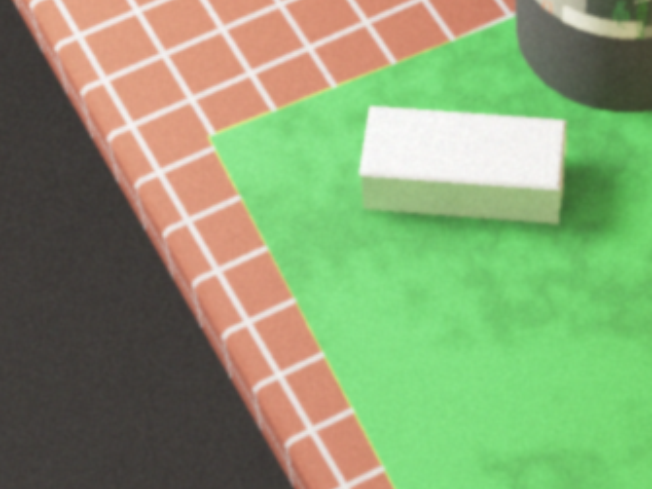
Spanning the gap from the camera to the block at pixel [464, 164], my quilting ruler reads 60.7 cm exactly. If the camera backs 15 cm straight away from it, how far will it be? 75.7 cm
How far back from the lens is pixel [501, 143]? 61 cm
